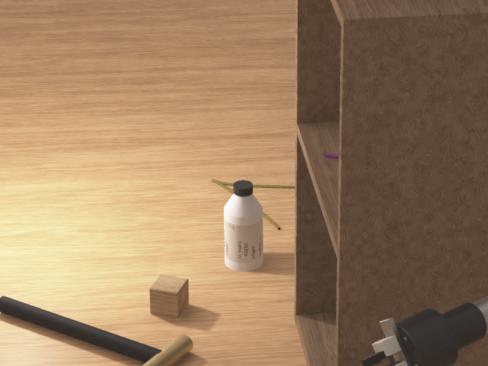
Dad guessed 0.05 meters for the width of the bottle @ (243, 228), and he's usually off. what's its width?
~0.06 meters.

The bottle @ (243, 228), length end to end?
~0.14 meters.

